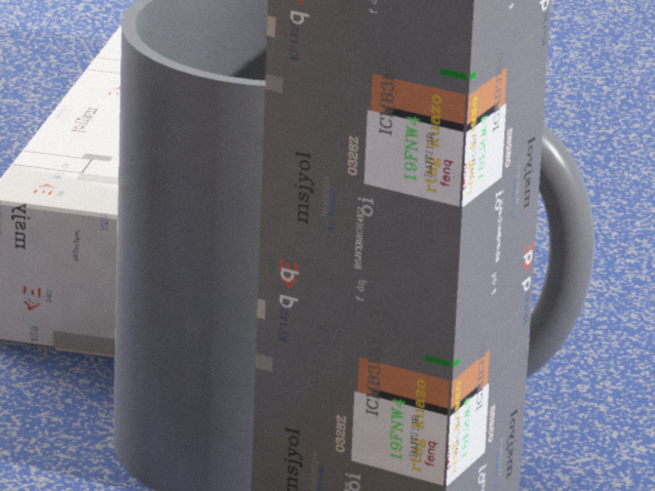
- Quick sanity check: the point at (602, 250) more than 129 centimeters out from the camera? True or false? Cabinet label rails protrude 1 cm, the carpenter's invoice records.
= False.
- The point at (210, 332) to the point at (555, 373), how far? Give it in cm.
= 11.8
